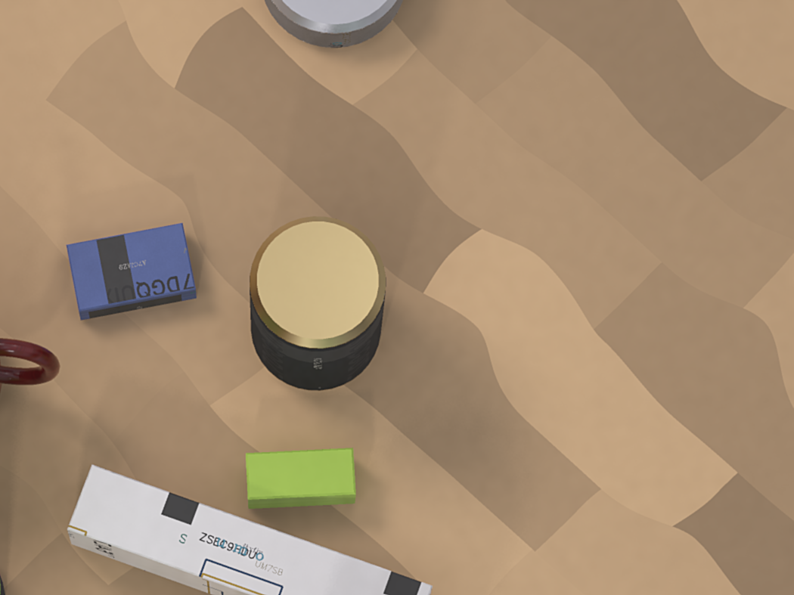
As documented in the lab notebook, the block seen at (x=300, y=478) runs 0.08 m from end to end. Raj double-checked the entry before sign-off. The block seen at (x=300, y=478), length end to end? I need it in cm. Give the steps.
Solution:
Real span = 8.0 cm (as stated)
So the length is 8.0 cm.
